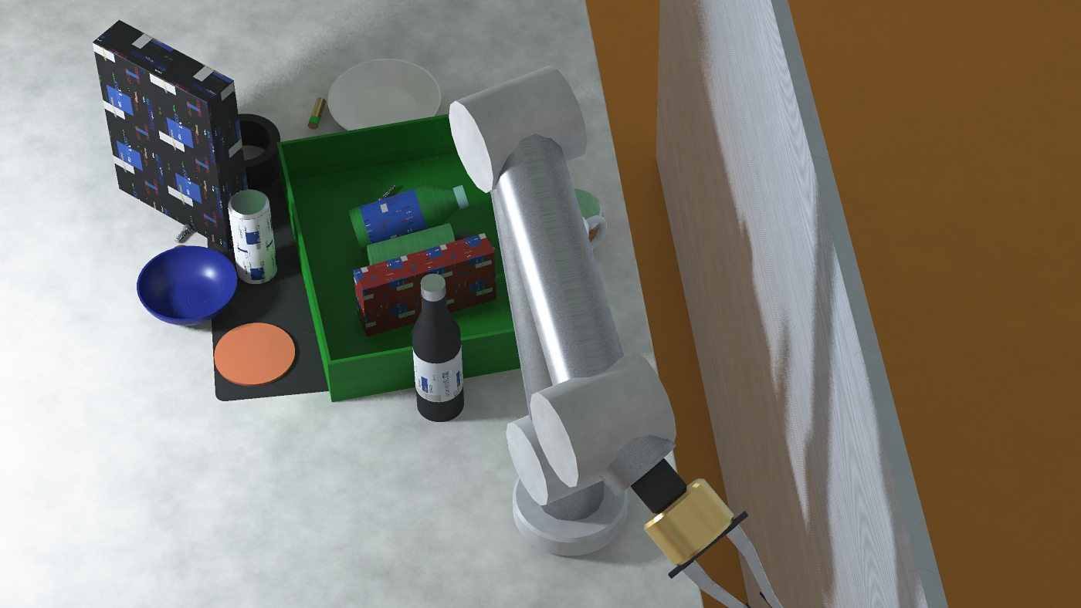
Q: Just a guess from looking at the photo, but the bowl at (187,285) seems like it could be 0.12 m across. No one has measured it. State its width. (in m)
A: 0.13
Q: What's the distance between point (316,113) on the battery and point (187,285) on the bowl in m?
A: 0.35
